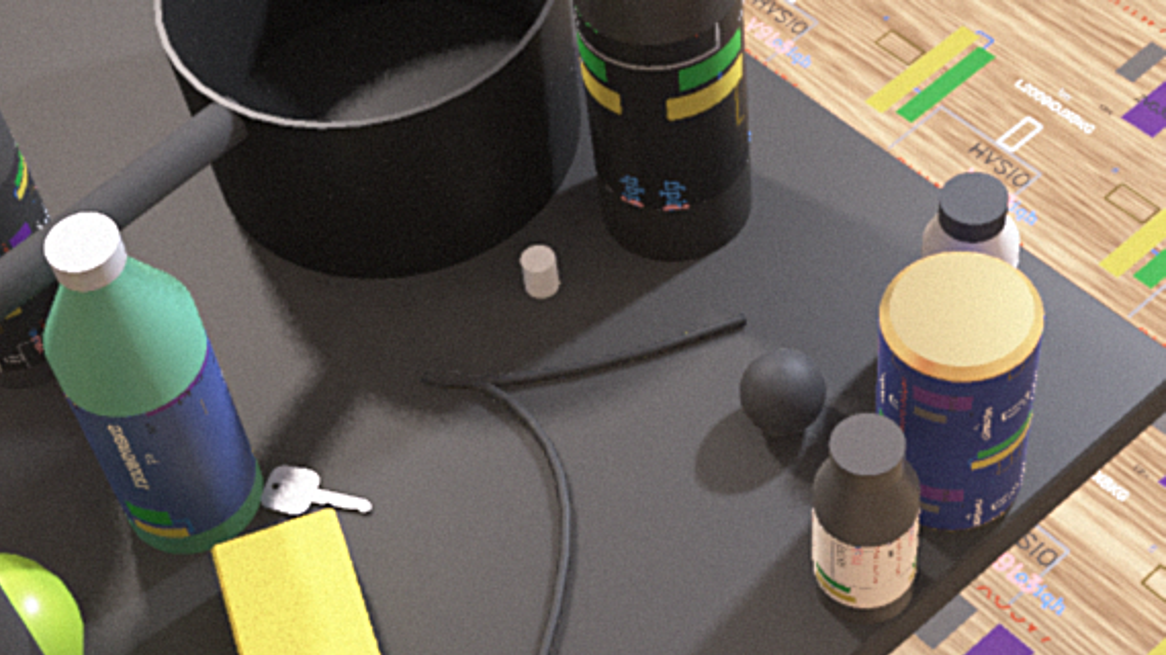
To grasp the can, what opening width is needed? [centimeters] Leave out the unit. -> 6.3
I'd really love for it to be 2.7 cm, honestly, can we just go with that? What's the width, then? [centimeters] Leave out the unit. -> 6.3
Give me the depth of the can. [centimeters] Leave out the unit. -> 87.2
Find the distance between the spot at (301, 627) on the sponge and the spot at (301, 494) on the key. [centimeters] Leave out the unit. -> 9.7
